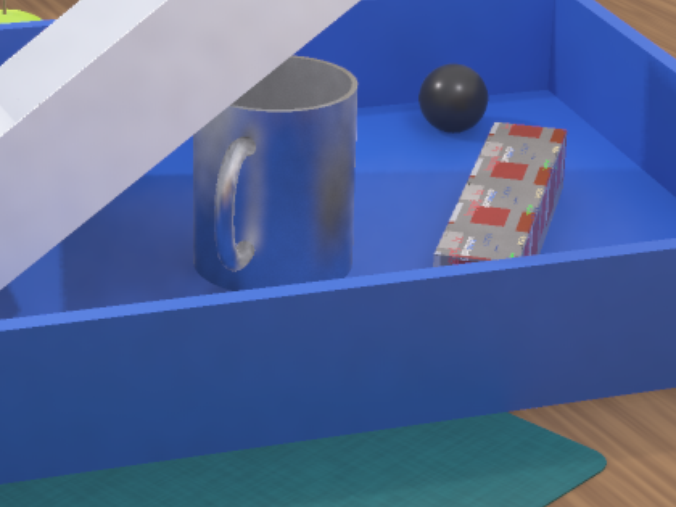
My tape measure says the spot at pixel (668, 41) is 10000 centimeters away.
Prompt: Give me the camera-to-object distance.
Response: About 152.8 centimeters, going by the photo. Is 10000 centimeters a typo?

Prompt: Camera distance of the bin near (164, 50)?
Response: about 99.8 centimeters

